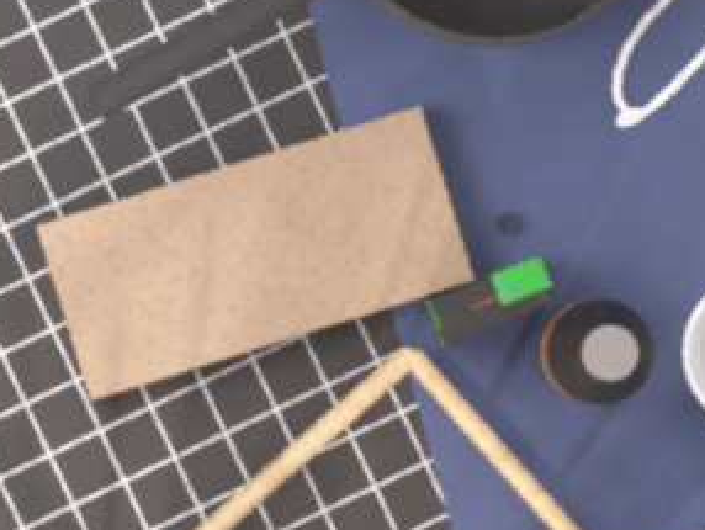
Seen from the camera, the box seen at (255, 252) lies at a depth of 3.19 metres.
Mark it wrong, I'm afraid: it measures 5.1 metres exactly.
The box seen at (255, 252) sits 5.1 metres from the camera.
